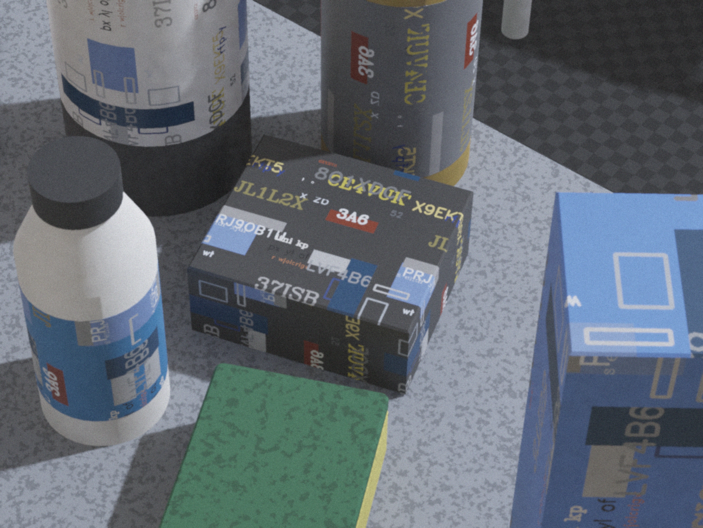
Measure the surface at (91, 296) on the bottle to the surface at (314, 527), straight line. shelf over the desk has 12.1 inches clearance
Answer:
about 4.2 inches
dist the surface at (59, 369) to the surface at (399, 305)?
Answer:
about 4.9 inches
